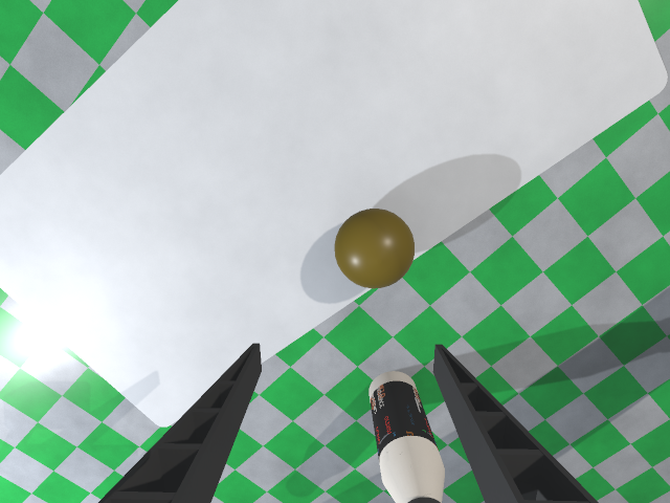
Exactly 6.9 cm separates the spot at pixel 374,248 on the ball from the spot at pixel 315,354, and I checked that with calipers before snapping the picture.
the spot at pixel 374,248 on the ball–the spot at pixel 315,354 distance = 6.9 cm.
